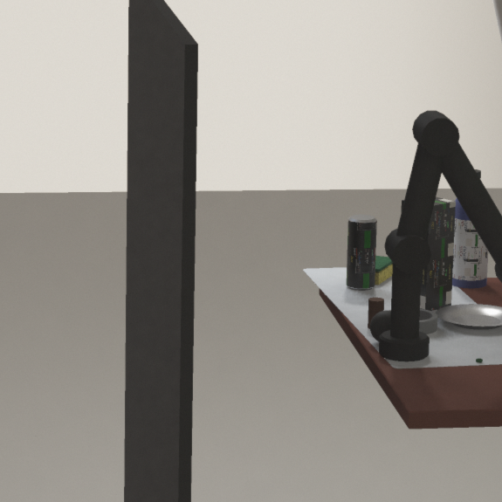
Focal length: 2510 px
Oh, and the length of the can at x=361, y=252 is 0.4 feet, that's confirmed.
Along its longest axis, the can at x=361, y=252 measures 0.4 feet.
